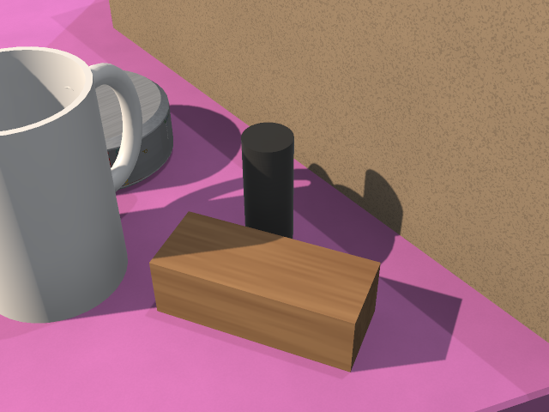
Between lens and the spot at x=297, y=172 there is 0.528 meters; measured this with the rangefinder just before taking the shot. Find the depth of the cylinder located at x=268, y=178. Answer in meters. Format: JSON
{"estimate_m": 0.423}

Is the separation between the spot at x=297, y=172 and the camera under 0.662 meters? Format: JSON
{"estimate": true}

